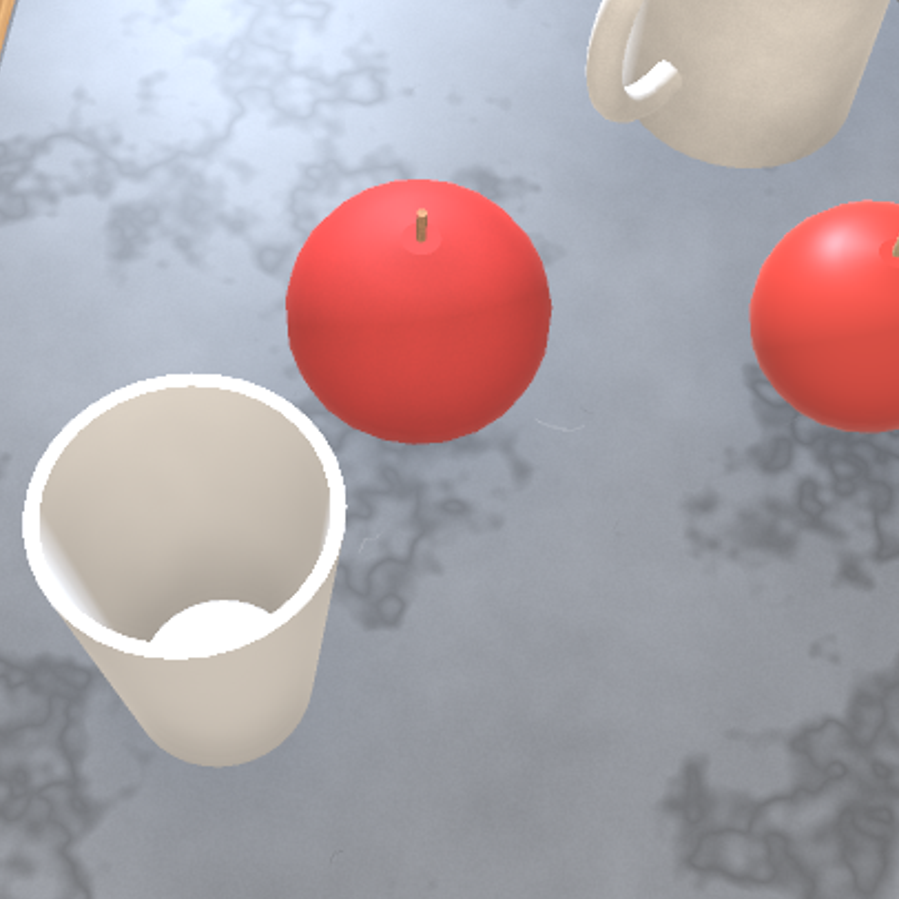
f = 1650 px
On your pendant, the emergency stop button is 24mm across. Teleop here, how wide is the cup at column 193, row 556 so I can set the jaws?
63mm
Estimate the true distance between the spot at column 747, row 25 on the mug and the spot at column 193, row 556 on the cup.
209mm
